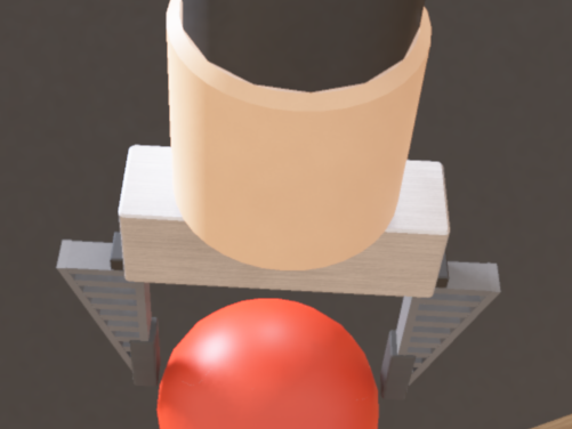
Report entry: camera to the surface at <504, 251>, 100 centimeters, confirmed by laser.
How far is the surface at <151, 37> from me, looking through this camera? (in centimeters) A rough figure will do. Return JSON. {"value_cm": 63}
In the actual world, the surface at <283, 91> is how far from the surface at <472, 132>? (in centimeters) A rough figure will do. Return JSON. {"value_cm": 64}
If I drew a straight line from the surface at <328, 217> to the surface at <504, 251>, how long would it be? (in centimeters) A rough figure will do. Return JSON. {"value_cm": 78}
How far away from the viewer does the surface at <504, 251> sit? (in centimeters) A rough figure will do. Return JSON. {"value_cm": 100}
